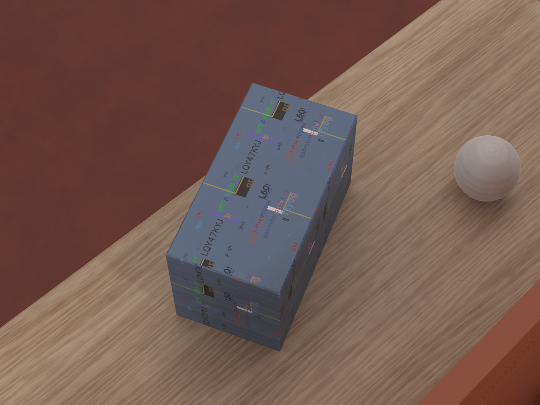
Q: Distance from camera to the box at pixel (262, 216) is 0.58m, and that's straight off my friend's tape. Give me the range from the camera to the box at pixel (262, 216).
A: 0.58m
